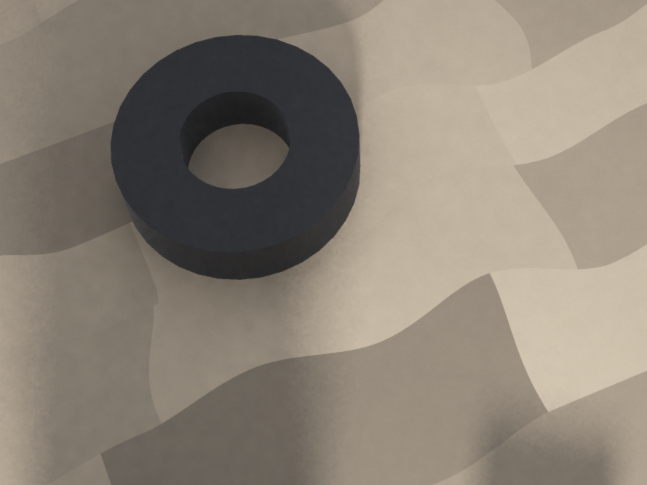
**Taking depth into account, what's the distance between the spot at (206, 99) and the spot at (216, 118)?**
13 millimetres

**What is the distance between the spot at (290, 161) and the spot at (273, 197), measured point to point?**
12 millimetres

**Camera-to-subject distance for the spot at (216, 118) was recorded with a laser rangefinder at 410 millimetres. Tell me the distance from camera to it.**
410 millimetres

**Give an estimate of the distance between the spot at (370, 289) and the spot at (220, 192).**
52 millimetres

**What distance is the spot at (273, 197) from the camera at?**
383 millimetres

